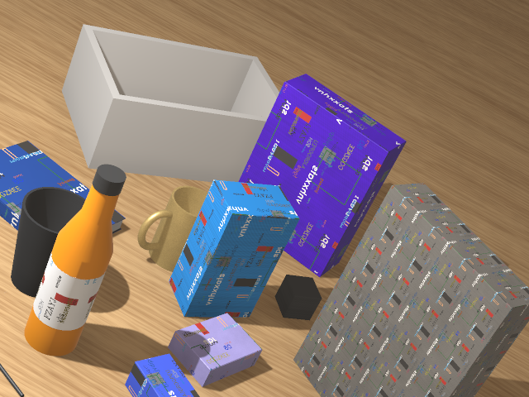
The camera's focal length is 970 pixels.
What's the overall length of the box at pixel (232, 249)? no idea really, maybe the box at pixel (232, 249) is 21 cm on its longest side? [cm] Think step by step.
Depth ≈ 119.4 cm
Opposite edges: (204, 316), (263, 184)
Size in the image = √((263 − 204)² + (316 − 184)²) = 145 px
True size = depth × size in the image / focal length = 119.4 × 145 / 970 = 17.8 cm
